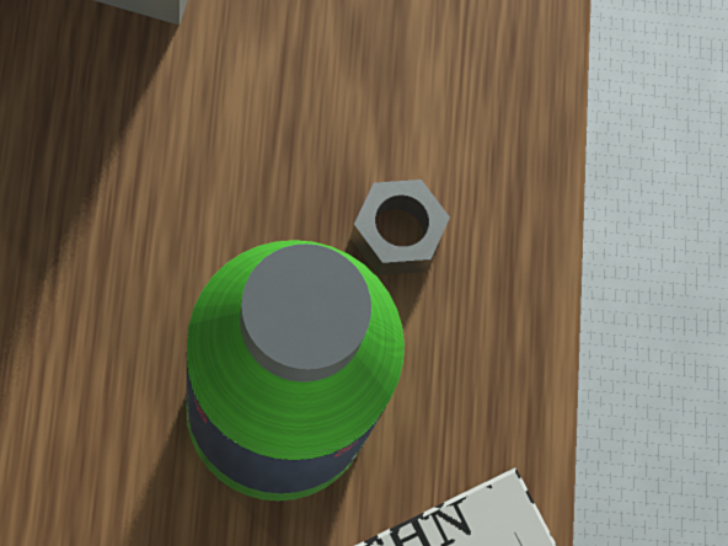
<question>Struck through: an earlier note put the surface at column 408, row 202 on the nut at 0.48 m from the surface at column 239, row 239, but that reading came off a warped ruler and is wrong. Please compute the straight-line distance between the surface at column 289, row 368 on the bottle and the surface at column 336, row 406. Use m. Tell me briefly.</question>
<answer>That's roughly 0.027 m.</answer>
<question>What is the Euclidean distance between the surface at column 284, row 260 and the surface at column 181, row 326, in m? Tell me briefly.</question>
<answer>Close to 0.123 m.</answer>
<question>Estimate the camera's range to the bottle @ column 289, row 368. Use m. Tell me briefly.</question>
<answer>0.363 m.</answer>
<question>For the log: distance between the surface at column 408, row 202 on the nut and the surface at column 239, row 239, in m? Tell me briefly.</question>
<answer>Roughly 0.054 m in a straight line.</answer>
